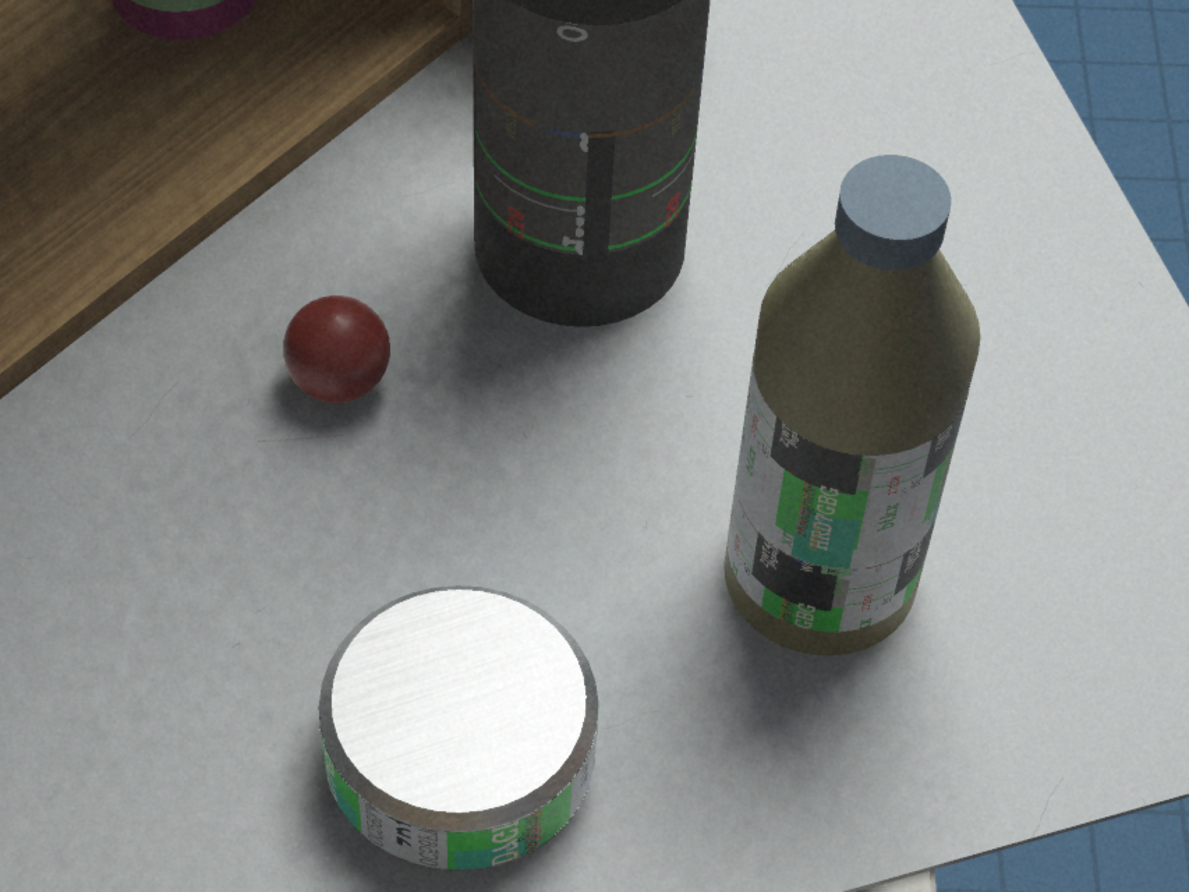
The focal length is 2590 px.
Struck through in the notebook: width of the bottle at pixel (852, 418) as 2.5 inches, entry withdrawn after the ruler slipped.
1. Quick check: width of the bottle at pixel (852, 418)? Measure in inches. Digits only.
2.4
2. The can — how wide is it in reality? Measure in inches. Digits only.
3.3
